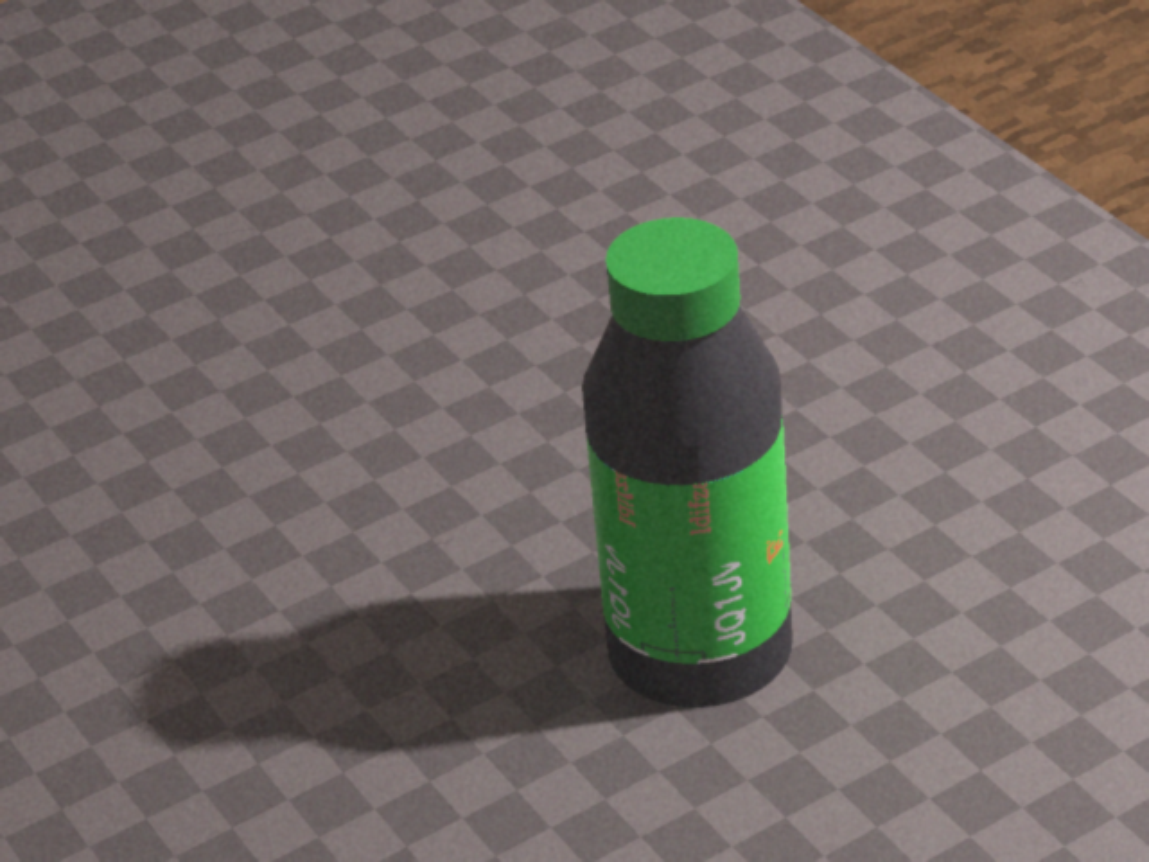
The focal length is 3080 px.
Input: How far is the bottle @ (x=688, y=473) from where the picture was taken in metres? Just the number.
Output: 0.71
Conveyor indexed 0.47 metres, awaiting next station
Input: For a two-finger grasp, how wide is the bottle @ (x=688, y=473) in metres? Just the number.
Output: 0.05
